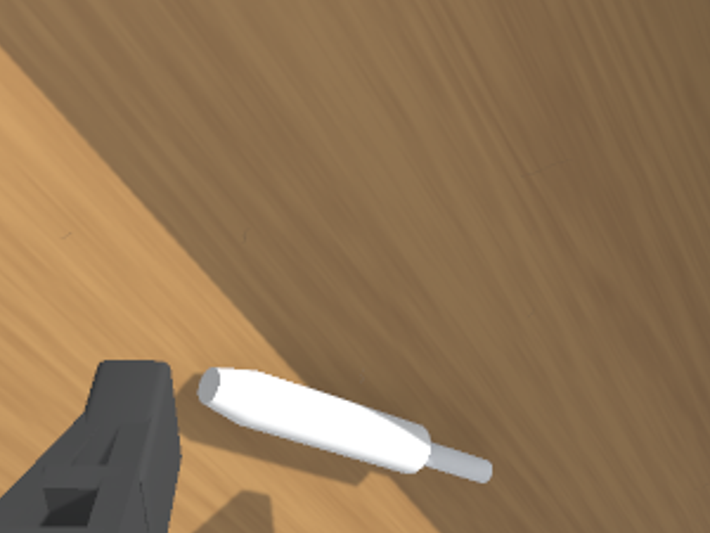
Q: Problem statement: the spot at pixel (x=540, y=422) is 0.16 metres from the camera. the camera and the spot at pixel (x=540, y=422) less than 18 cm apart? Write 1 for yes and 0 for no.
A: 1
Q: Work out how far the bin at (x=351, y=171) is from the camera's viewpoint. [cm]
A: 12.5 cm
